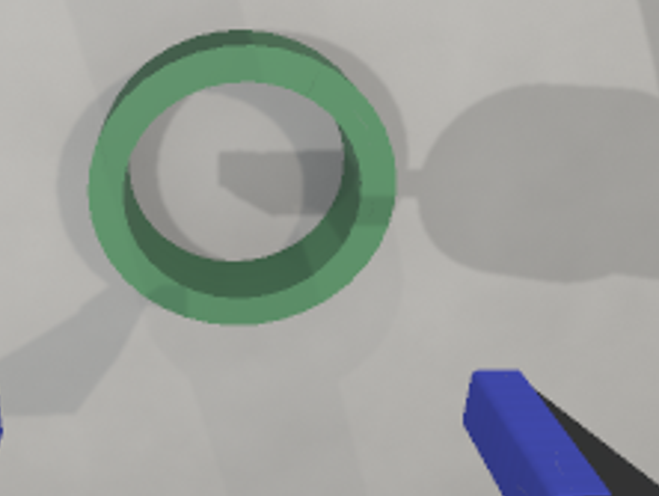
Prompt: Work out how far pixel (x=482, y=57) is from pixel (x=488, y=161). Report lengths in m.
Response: 0.038

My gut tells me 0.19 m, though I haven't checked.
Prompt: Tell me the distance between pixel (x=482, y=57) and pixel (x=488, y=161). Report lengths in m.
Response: 0.038

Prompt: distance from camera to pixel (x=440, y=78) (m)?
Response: 0.22

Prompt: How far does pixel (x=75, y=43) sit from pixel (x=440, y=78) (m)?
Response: 0.123

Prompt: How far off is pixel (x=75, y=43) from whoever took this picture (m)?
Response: 0.186

